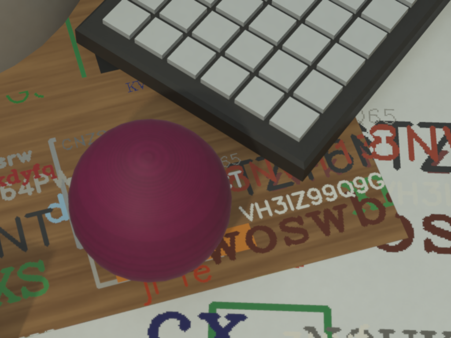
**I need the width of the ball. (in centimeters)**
My estimate is 6.5 cm.

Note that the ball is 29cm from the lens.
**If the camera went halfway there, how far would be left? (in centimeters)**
It works out to 14.5 cm.

